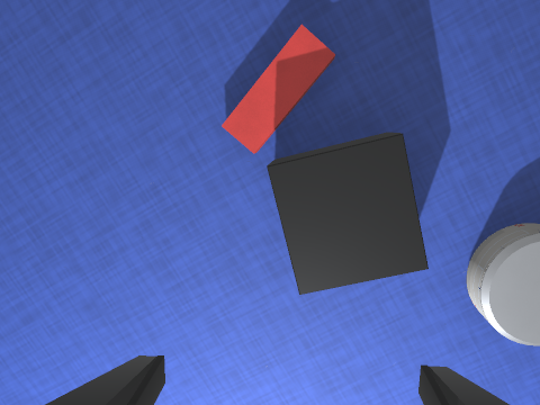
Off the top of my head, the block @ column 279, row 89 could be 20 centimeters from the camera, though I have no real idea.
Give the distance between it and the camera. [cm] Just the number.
27.1

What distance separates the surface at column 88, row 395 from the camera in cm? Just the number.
8.3

